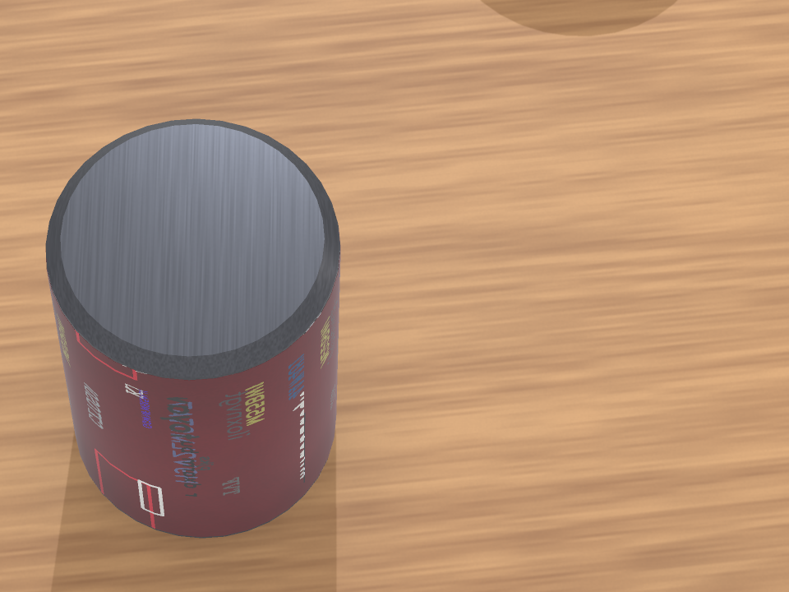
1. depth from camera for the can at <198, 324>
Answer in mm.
684mm
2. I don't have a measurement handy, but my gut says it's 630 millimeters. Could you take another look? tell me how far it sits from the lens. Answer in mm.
684mm
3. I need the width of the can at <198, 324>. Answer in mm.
71mm
